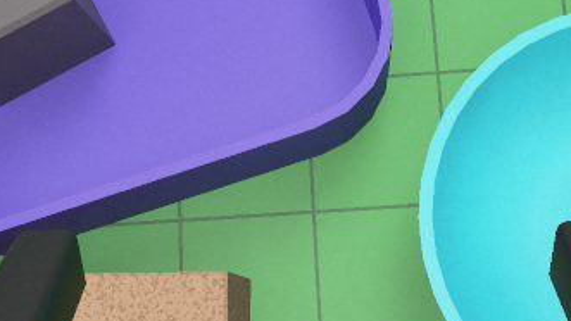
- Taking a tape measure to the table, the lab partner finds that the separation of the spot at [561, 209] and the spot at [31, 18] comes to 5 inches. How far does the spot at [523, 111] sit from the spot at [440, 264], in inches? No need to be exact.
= 2
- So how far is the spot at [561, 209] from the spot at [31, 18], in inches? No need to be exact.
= 5
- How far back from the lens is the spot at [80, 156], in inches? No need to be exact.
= 8
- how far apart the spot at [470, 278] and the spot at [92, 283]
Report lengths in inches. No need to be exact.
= 3
